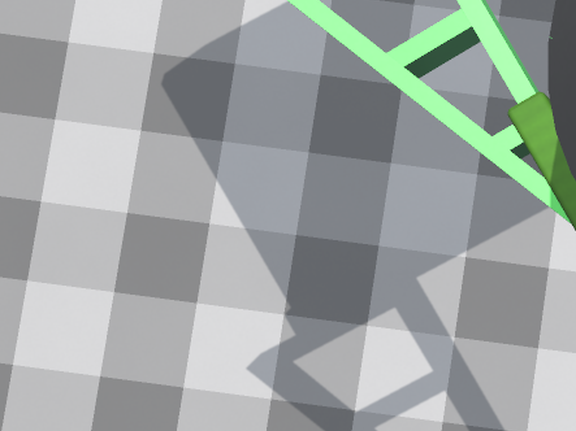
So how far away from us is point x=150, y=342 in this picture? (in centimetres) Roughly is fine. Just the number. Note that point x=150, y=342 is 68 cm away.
68
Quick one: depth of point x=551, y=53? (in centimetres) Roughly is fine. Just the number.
39
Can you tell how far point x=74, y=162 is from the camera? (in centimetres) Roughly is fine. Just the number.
69
